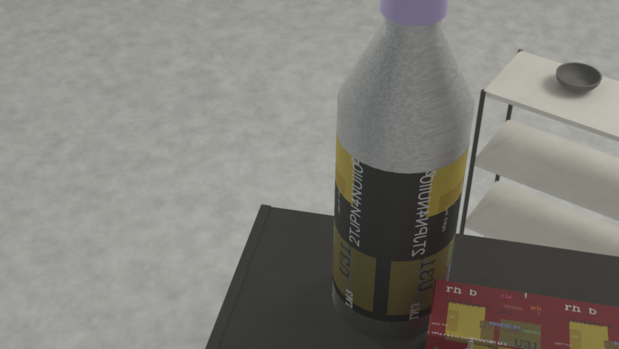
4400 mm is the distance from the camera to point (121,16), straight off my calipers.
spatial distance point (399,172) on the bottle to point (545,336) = 137 mm
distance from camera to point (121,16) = 4400 mm
